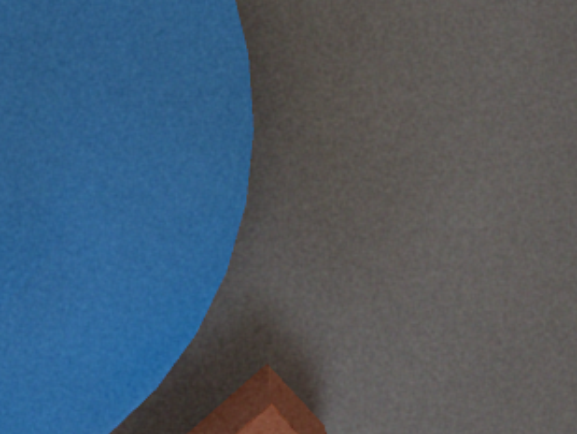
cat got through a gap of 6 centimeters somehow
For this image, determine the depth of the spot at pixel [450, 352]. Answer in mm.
191
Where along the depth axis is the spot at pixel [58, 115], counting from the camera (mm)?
174
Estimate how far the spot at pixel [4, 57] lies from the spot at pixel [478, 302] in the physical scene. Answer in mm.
160
